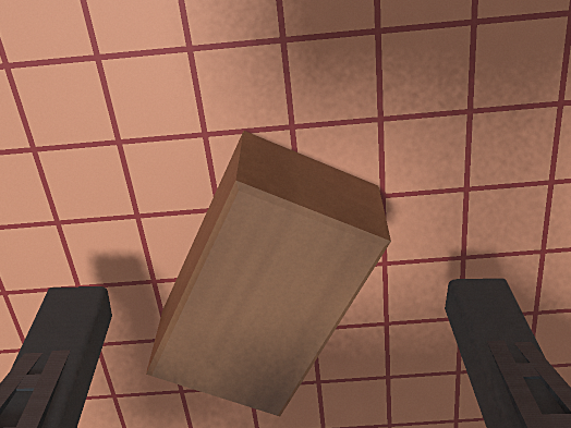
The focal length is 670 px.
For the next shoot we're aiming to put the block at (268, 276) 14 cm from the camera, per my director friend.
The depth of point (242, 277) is 12 cm.
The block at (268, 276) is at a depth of 12 cm.
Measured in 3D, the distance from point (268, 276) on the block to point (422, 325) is 5 cm.
